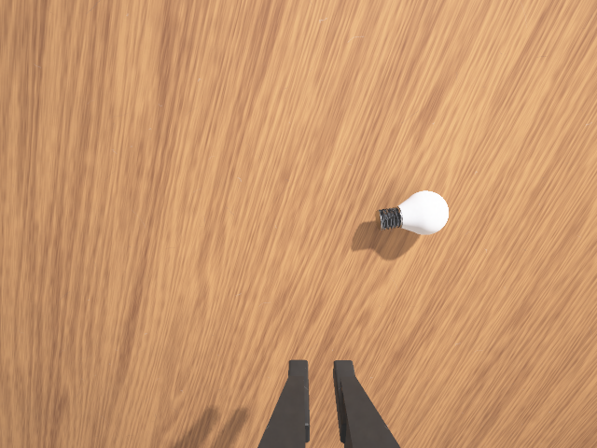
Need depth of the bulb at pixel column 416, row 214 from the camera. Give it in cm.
19 cm
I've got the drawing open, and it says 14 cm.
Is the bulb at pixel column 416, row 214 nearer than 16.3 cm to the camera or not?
yes
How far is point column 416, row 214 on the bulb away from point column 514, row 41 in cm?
7.2 cm
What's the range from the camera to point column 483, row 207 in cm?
15.8 cm
